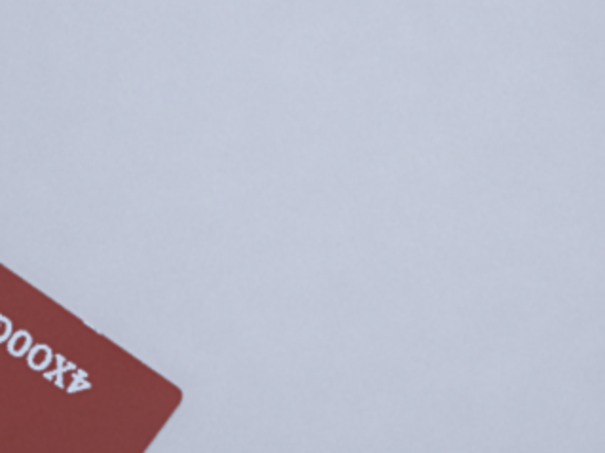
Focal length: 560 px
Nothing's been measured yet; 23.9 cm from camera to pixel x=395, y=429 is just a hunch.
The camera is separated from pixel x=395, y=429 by 15.2 cm.
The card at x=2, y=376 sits 15.2 cm from the camera.
